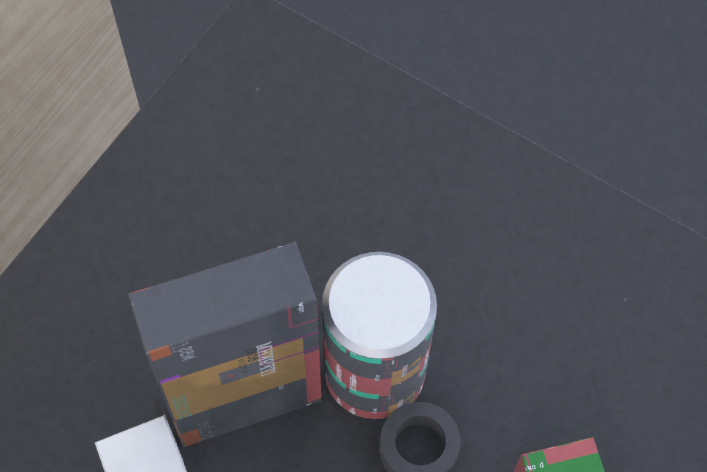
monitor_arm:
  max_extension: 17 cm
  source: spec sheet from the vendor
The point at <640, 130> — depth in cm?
182.8 centimeters
